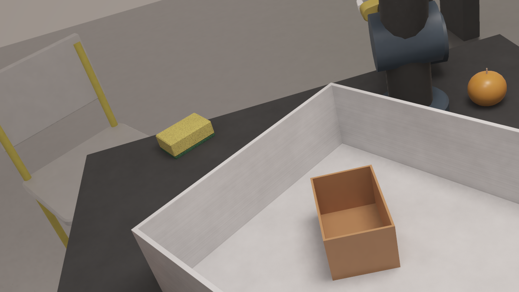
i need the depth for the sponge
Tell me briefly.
102 centimeters, roughly.

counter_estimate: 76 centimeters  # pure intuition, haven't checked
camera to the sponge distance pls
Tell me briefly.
102 centimeters.

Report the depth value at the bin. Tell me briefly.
Maybe 78 centimeters.

